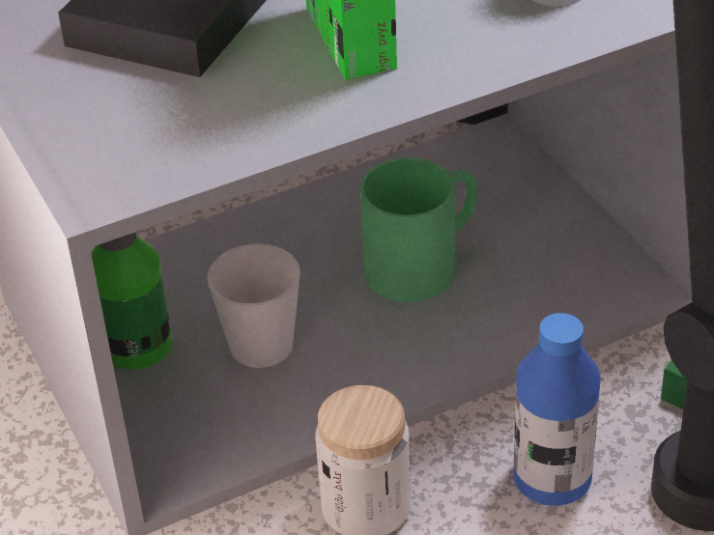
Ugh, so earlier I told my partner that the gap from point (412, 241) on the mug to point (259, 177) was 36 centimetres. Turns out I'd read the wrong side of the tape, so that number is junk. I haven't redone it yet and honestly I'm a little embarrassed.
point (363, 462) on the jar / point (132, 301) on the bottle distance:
24.8 centimetres
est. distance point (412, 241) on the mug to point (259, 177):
29.2 centimetres
